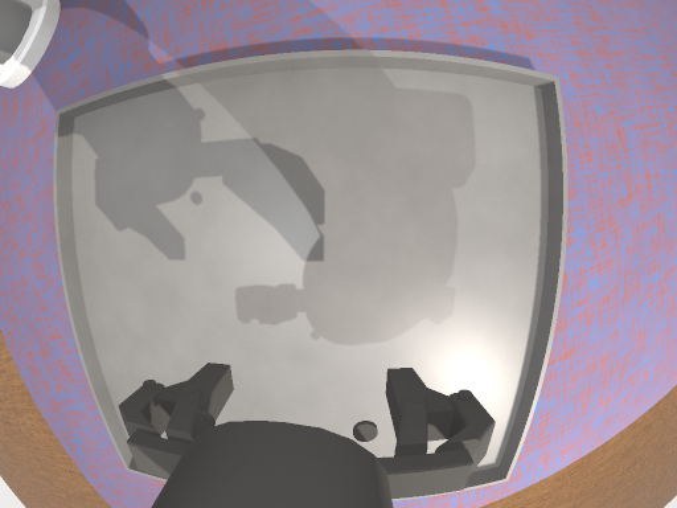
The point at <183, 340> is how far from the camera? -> 6.4 inches
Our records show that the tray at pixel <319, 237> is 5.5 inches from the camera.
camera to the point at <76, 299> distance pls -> 5.5 inches
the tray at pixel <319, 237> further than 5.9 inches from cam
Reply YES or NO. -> NO
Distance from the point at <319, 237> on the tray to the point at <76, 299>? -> 5.9 inches
